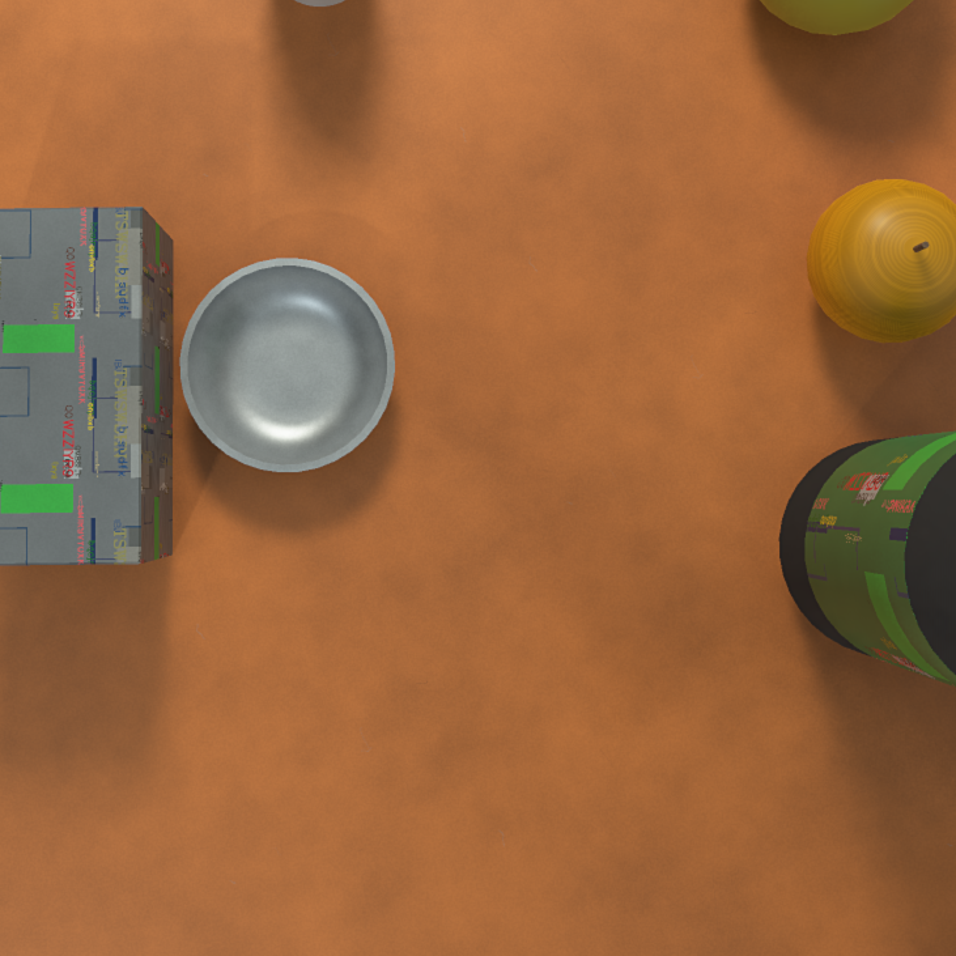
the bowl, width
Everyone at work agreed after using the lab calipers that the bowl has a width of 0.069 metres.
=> 0.069 metres
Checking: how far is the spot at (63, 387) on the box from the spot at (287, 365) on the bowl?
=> 0.086 metres
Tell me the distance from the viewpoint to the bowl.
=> 0.504 metres
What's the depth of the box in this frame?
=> 0.444 metres
